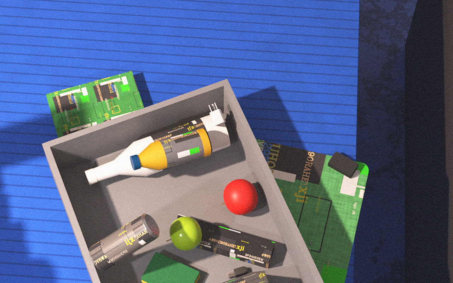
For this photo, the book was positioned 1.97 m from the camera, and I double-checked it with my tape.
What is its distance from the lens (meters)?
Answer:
1.97
